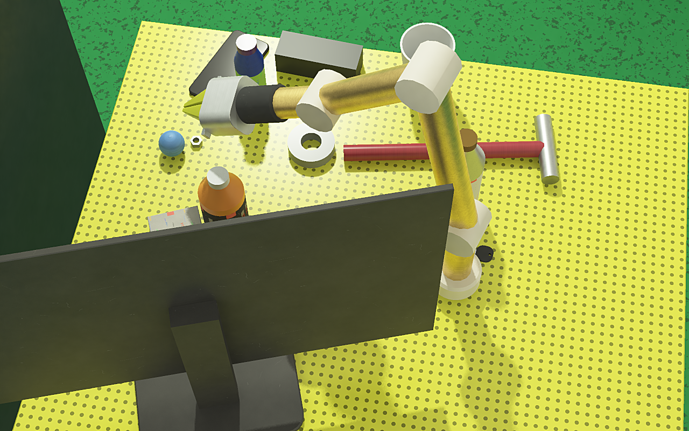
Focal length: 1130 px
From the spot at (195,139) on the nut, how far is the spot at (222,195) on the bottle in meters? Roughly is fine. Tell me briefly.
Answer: Around 0.2 m.
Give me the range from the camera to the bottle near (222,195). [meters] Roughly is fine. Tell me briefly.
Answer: 1.6 m from the camera.
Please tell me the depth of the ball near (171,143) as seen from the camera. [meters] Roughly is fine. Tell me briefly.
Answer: Approximately 1.7 m.
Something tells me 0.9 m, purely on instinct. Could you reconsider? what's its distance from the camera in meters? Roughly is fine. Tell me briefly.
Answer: The camera is 1.7 m from the ball near (171,143).
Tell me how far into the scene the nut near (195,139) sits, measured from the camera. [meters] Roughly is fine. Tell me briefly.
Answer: 1.7 m, roughly.
